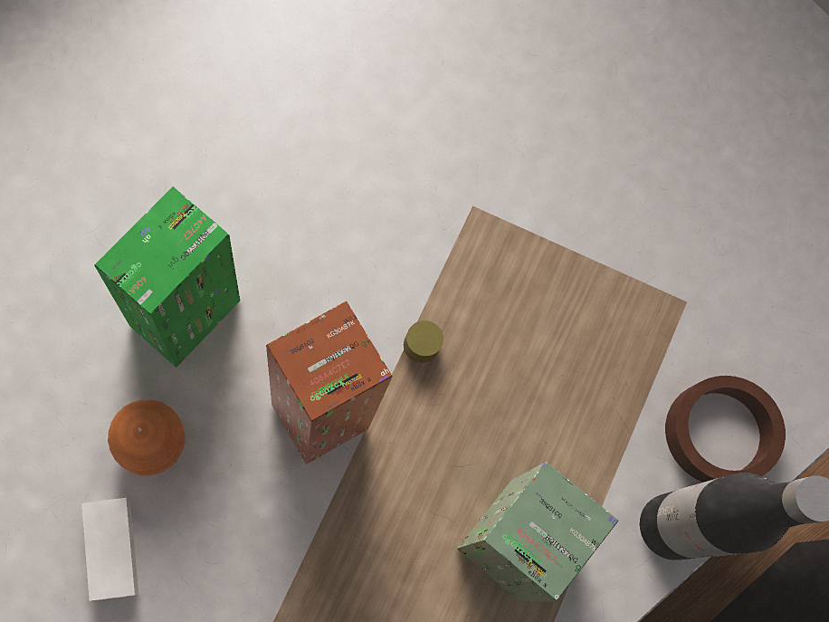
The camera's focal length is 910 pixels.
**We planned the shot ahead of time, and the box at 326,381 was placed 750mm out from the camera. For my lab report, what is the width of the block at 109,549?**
50mm

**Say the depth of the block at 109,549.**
934mm

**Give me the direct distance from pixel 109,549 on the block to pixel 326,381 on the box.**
329mm

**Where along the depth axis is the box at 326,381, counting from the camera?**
750mm

